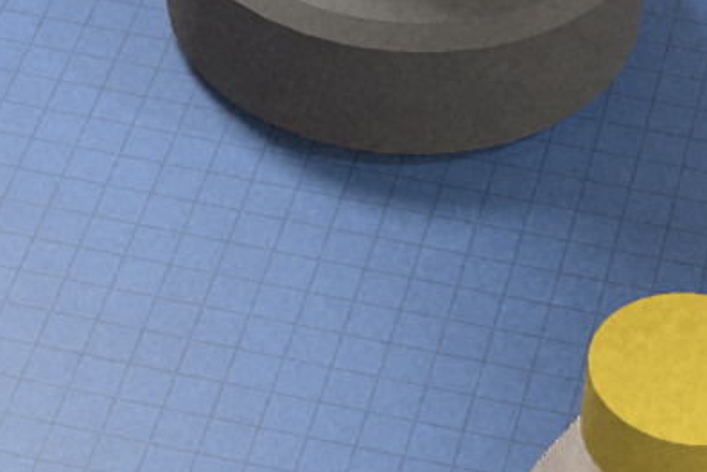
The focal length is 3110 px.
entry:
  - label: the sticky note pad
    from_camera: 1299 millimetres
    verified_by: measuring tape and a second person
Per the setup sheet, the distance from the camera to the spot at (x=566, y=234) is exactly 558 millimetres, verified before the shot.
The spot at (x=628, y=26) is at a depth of 579 millimetres.
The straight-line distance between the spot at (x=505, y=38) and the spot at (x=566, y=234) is 37 millimetres.
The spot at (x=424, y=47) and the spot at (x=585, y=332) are 58 millimetres apart.
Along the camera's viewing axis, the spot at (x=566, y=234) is 558 millimetres out.
